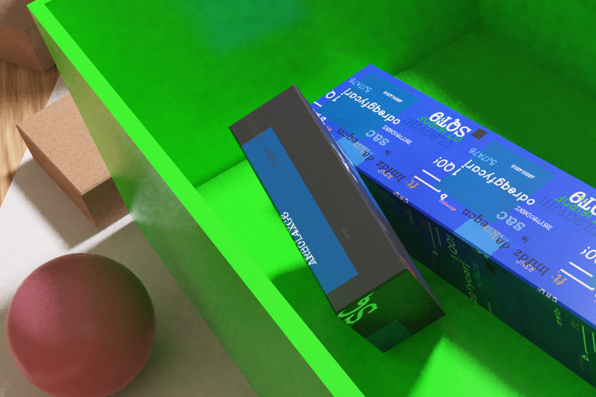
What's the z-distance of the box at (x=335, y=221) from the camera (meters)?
~0.364 meters
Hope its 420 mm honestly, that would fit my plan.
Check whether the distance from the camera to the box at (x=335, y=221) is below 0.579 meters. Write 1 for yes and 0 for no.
1
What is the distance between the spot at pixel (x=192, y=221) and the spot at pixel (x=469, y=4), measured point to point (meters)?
~0.261 meters
